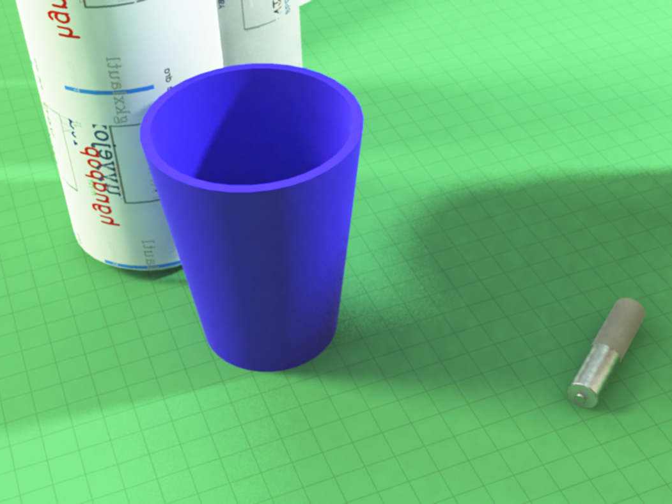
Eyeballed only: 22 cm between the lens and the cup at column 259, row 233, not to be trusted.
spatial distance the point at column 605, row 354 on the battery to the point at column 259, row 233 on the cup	12 cm
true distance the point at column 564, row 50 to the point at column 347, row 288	19 cm
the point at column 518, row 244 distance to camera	39 cm
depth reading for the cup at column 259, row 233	30 cm
